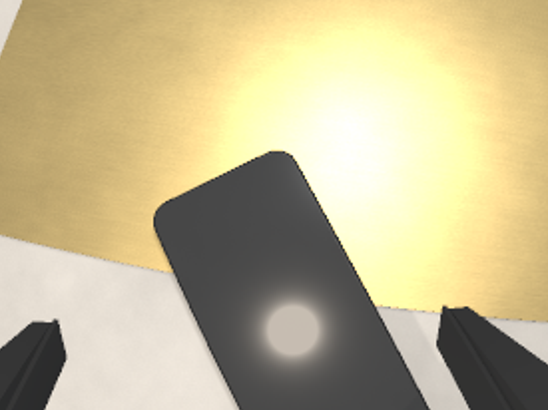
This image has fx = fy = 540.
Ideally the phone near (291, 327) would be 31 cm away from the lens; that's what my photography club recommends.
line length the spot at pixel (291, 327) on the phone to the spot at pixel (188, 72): 14.6 cm.
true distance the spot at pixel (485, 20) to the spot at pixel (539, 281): 15.2 cm.
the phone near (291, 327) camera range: 24.3 cm.
